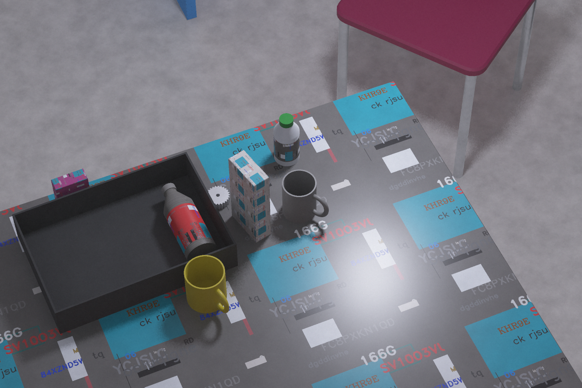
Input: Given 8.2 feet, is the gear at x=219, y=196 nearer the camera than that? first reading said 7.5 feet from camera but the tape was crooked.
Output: no
